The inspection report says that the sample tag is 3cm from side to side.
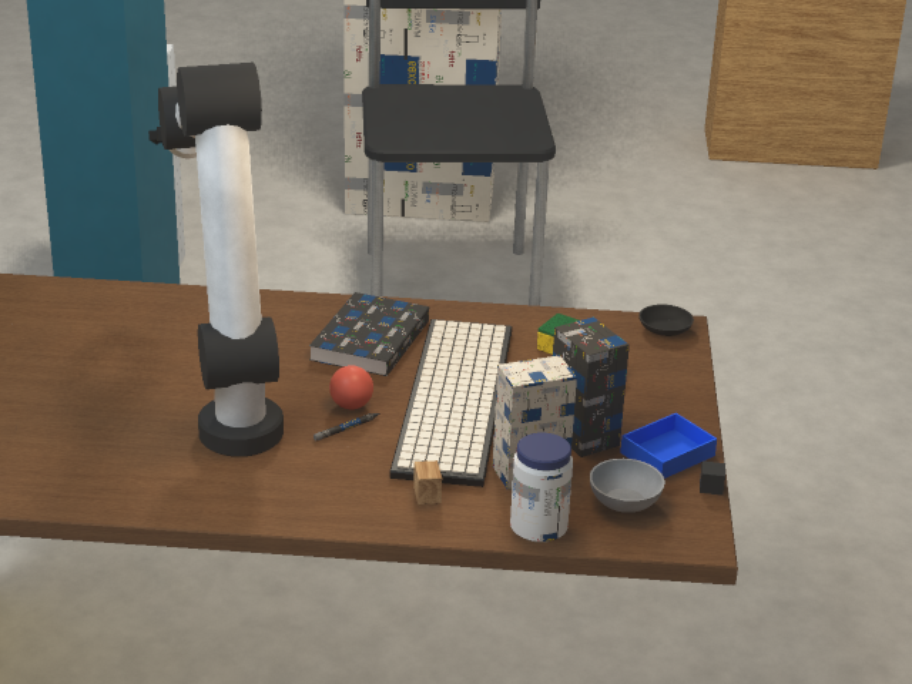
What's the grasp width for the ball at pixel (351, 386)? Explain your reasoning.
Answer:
Depth: about 242.9 cm
Endpoints: (329, 386), (372, 386)
Size in pixels = 372 - 329 = 43 px
Focal length: about 1690 px
True size = depth * size in pixels / focal length = 242.9 * 43 / 1690 = 6.2 cm
